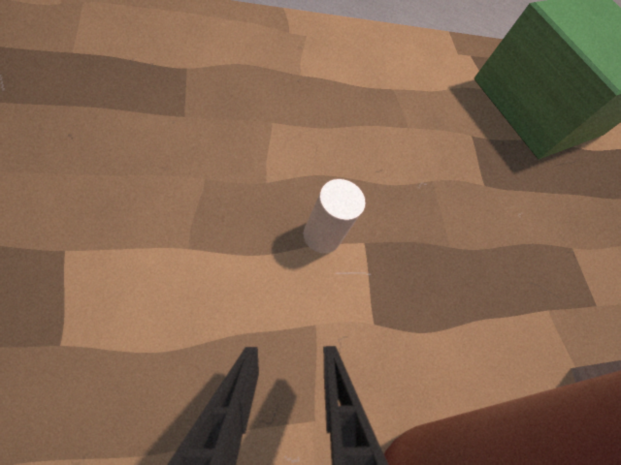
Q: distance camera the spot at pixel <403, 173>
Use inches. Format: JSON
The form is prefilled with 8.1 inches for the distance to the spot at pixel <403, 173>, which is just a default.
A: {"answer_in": 7.1}
